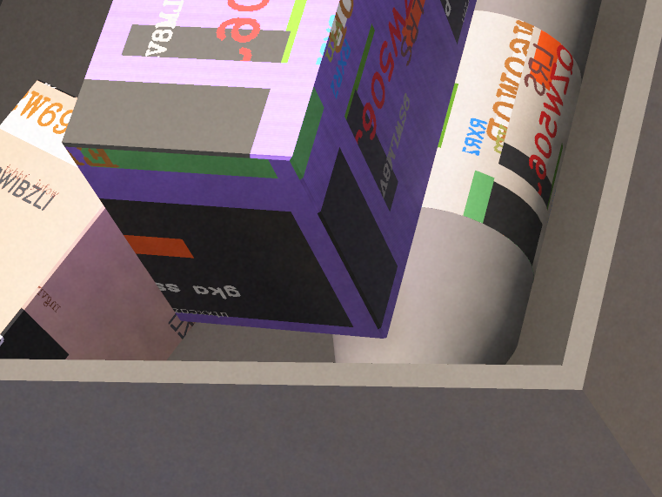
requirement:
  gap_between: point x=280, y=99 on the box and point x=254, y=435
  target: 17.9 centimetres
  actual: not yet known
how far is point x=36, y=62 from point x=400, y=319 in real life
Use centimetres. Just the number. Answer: 27.5
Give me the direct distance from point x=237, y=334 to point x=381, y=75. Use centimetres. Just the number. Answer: 15.5
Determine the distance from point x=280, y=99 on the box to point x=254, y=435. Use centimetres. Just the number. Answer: 13.5
